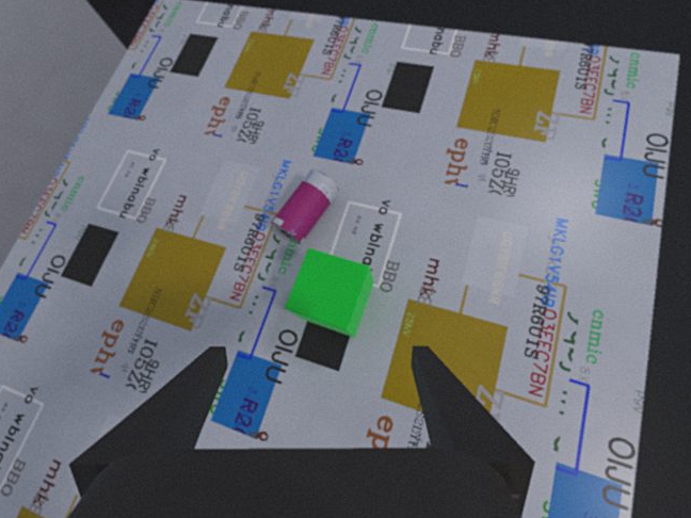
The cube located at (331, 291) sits 10.5 in from the camera.
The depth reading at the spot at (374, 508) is 2.6 in.
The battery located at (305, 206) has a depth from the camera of 12.3 in.
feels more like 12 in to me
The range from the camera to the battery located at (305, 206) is 12.3 in.
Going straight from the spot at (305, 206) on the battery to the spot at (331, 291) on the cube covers 3.4 in.
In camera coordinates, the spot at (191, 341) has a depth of 12.7 in.
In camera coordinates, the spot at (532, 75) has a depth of 14.1 in.
